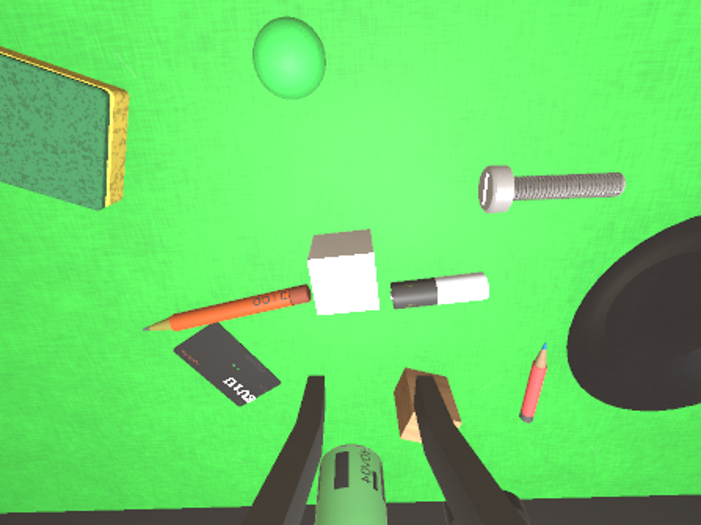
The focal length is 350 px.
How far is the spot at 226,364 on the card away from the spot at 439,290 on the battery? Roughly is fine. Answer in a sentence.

The spot at 226,364 on the card and the spot at 439,290 on the battery are 20 centimeters apart.

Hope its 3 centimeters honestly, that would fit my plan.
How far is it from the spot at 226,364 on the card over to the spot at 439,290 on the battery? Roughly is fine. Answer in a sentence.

Going straight from the spot at 226,364 on the card to the spot at 439,290 on the battery covers 20 centimeters.

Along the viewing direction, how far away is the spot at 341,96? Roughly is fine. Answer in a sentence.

Relative to the camera, the spot at 341,96 sits at a depth of 22 centimeters.

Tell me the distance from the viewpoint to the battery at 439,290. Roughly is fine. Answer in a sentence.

The battery at 439,290 sits 26 centimeters from the camera.

